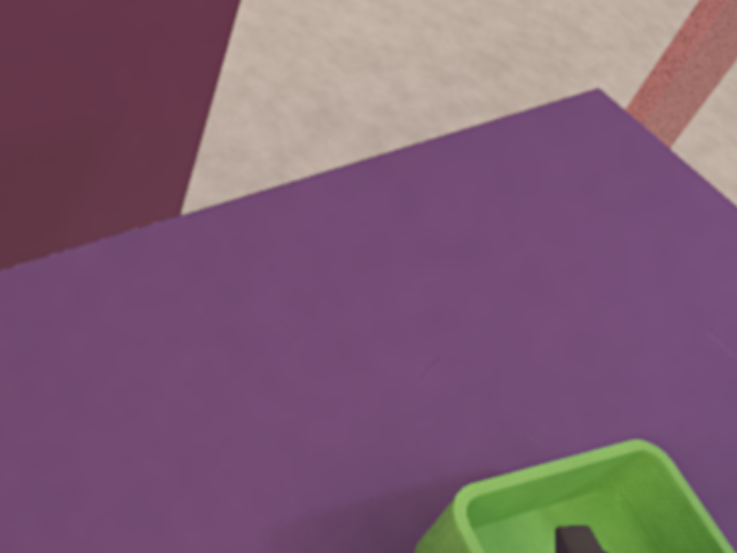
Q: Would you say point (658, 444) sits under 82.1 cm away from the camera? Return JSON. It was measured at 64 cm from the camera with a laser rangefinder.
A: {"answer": true}
